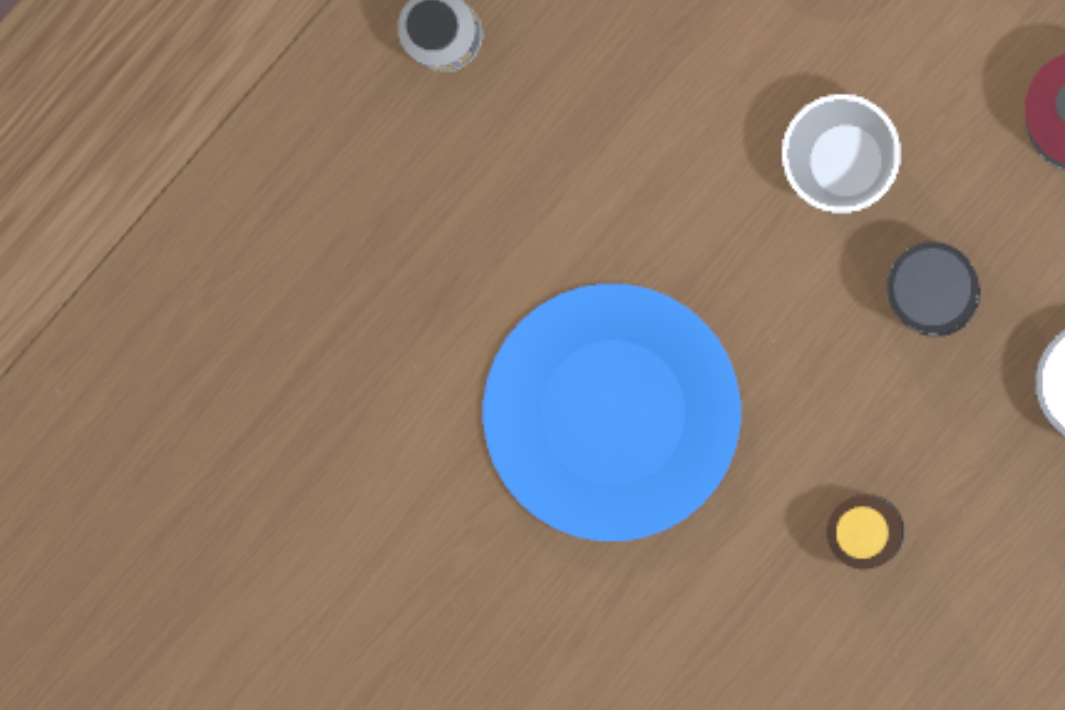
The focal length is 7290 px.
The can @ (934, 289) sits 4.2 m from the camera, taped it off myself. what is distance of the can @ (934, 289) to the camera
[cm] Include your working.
Distance = 420.0 cm (from the question)
So the depth is 420.0 cm.
